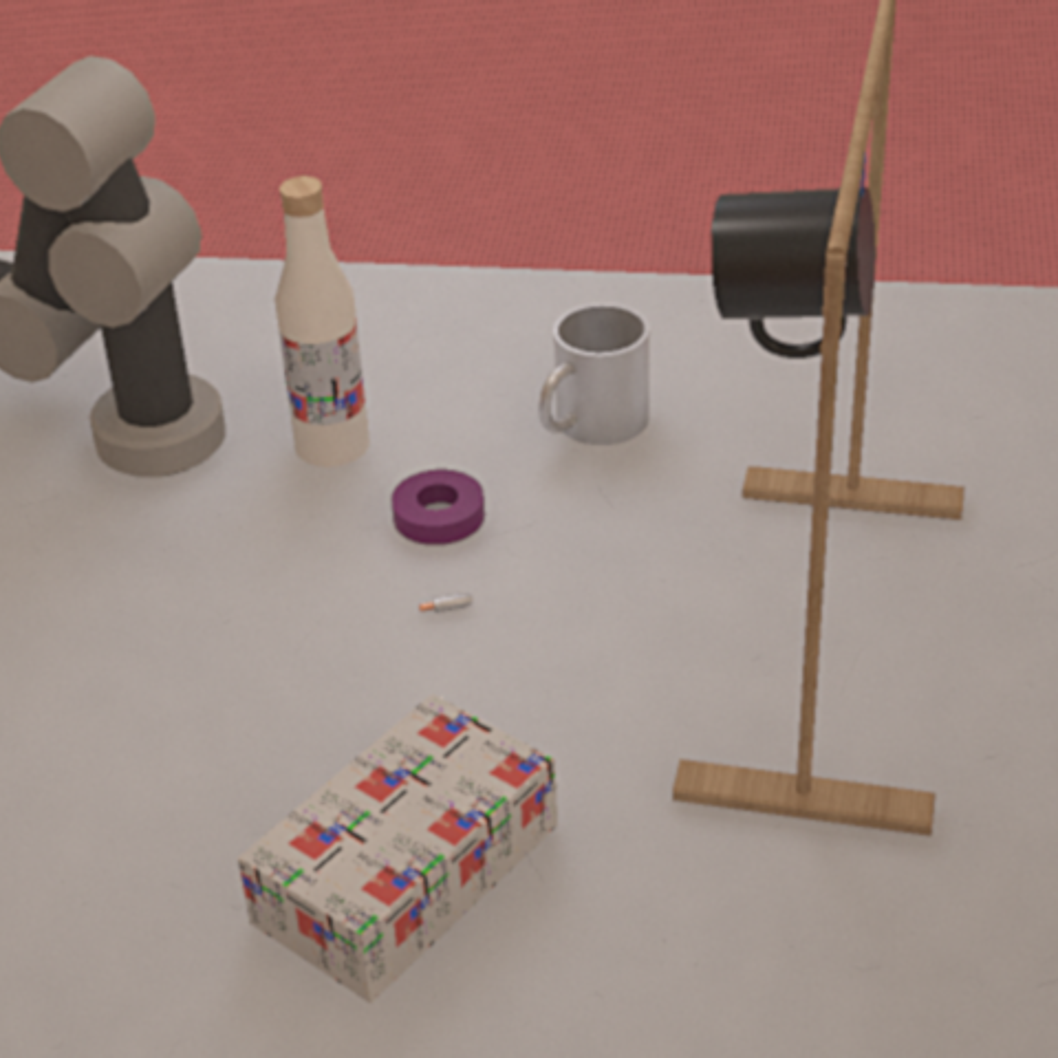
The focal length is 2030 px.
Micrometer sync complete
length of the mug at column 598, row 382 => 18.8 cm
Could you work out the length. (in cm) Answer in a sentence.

The overall length of the mug at column 598, row 382 works out to 18.8 cm.

